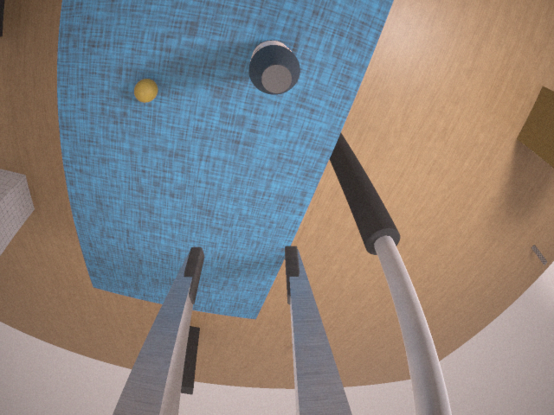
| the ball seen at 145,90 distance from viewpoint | 37 cm. |
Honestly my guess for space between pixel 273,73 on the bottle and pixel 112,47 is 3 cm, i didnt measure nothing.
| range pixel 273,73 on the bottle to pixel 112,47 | 31 cm. |
